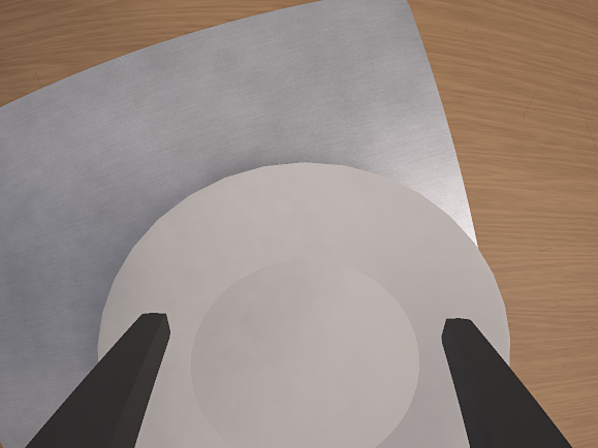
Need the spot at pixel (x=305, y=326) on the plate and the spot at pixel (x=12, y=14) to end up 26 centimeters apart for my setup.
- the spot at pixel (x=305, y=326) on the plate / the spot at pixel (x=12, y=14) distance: 23 centimeters
